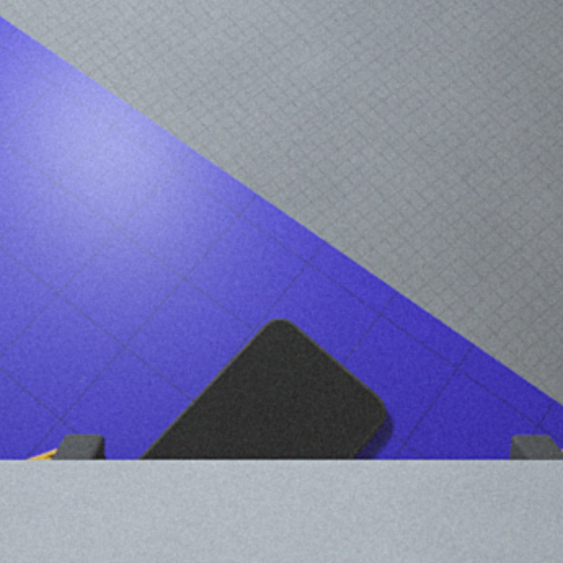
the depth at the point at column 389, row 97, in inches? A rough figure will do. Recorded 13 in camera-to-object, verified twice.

It's 13 in away.

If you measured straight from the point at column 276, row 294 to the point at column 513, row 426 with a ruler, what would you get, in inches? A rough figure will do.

Straight line: 4 in.

